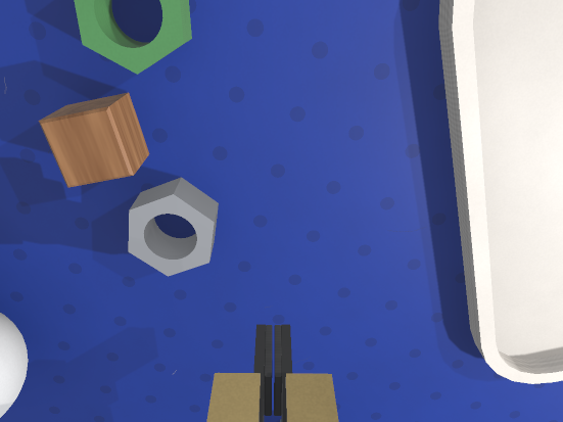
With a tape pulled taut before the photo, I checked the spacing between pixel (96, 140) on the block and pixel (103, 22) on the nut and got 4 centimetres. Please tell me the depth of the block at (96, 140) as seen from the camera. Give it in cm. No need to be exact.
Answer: around 15 centimetres
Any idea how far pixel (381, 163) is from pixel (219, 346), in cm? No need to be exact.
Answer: around 13 centimetres
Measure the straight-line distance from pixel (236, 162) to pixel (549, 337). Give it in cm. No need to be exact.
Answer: around 18 centimetres
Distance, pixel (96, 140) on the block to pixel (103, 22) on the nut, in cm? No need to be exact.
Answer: 4 centimetres
